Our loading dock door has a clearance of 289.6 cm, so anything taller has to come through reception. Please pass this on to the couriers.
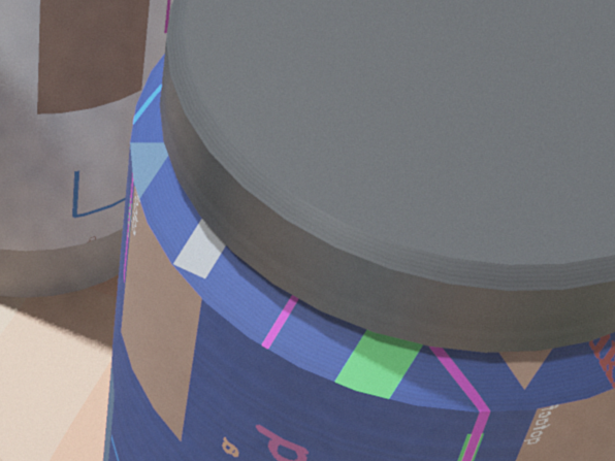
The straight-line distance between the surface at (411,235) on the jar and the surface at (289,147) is 1.8 cm.
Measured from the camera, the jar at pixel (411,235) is 17 cm away.
